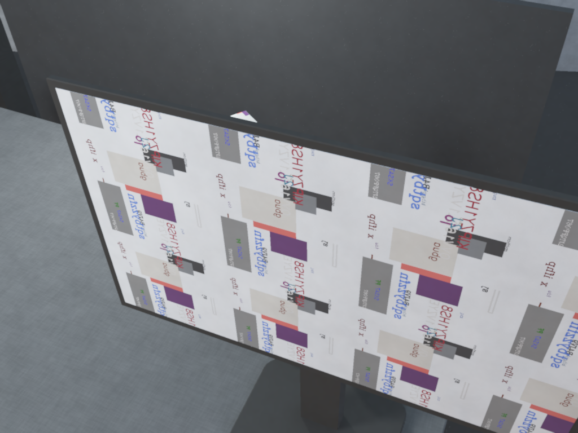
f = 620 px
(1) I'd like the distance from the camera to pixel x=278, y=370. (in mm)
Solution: 935 mm
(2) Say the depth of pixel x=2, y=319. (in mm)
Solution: 1027 mm
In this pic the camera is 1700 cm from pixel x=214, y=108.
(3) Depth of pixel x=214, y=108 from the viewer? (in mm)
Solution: Roughly 1665 mm. The 1700 cm figure must have the wrong number or unit.
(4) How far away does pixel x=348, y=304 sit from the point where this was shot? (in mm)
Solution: 651 mm
